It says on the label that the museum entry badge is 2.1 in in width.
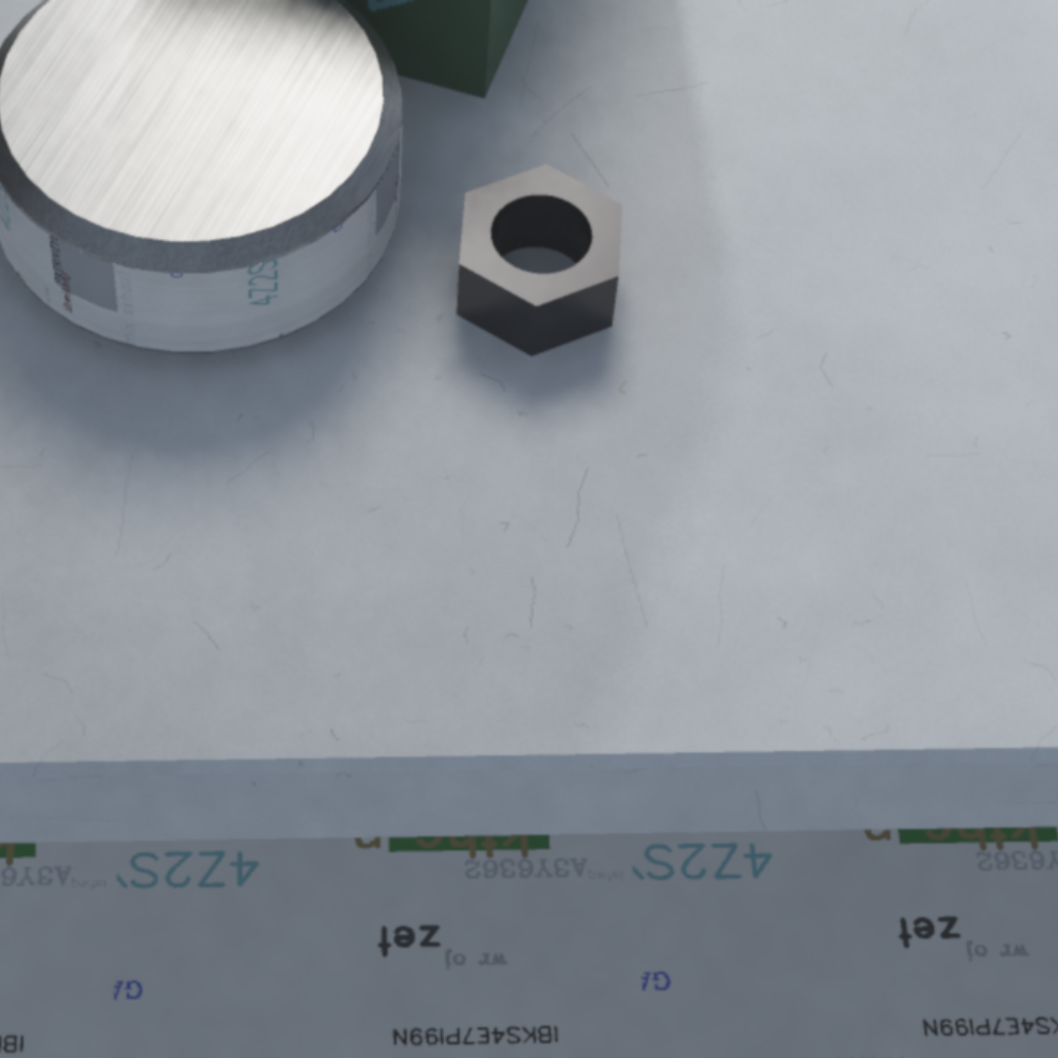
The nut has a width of 1.3 in.
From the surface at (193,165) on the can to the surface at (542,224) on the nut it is 3 in.
